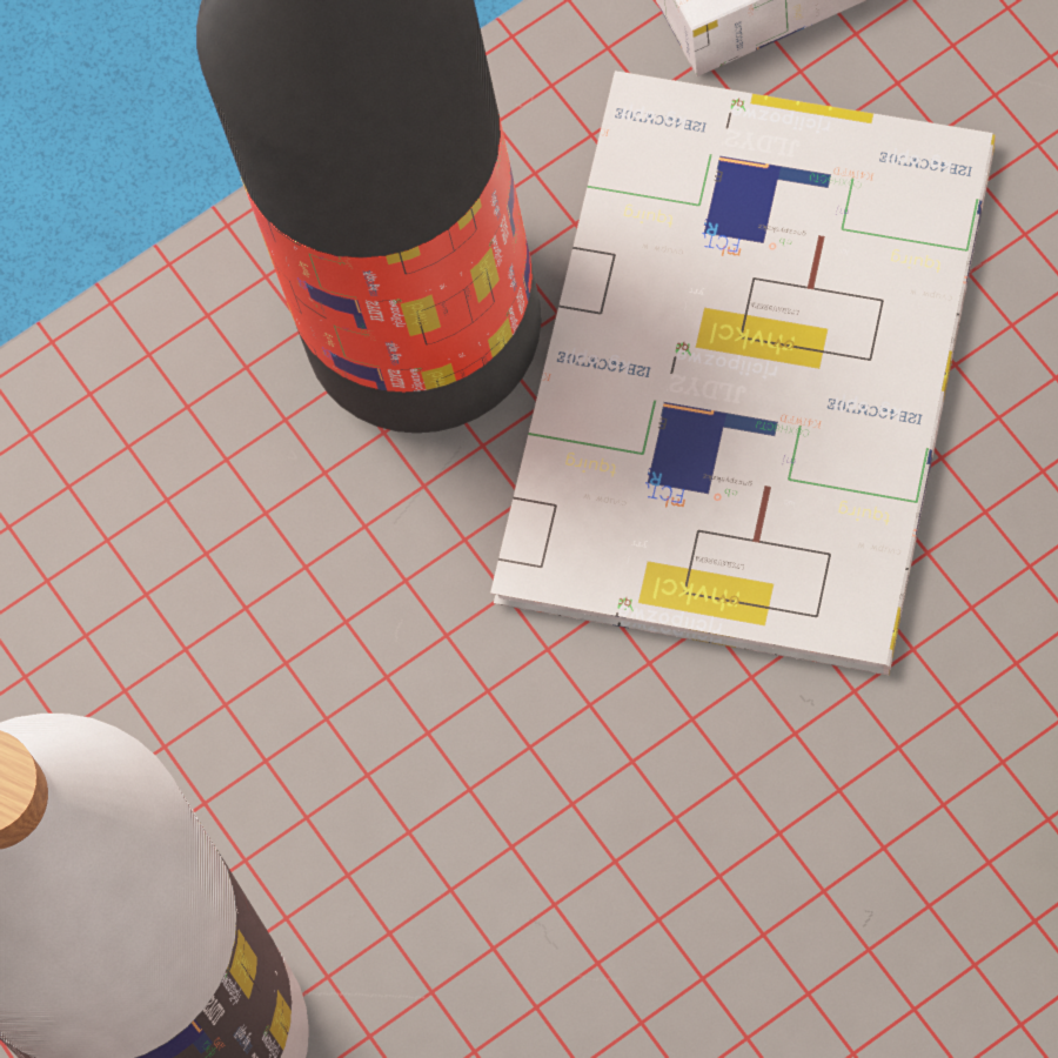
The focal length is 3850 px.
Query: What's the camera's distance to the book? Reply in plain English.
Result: About 1.39m.
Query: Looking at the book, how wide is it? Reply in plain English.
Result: Just about 0.14m.
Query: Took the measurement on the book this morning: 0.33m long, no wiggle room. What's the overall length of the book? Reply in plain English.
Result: 0.33m, going by the figure you gave.
